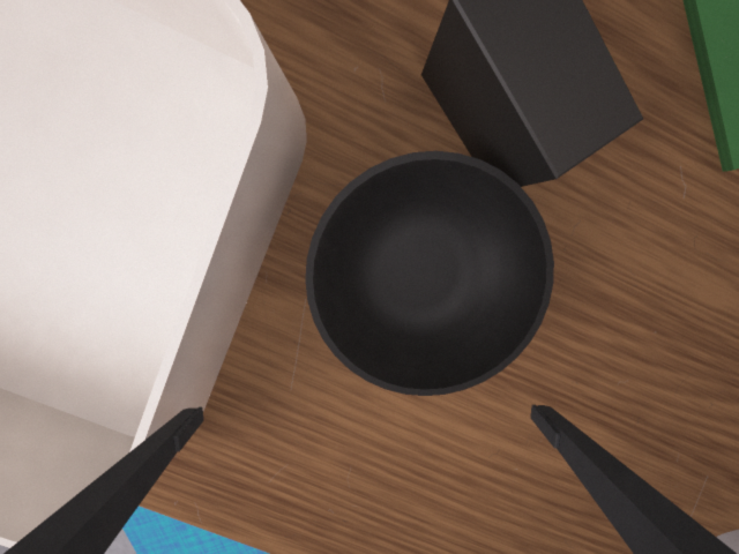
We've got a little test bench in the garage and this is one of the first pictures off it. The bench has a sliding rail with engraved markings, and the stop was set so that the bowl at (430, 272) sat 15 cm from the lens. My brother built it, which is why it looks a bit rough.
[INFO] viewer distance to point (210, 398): 16.4 cm
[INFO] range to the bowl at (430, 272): 15 cm
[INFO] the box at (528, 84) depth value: 9.3 cm
